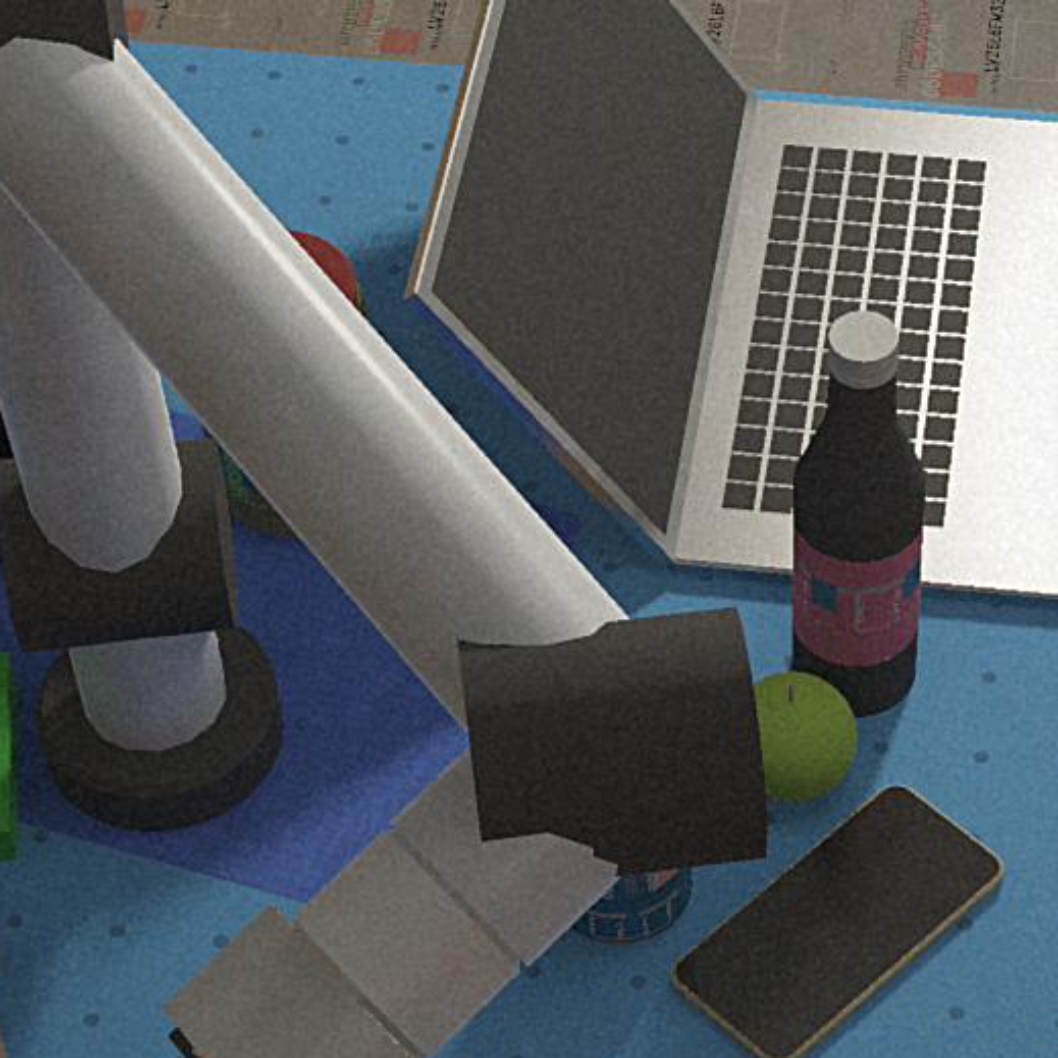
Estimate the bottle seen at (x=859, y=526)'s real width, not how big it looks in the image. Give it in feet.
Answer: 0.2 feet
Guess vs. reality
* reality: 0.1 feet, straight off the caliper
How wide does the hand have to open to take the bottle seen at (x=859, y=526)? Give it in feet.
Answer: 0.1 feet
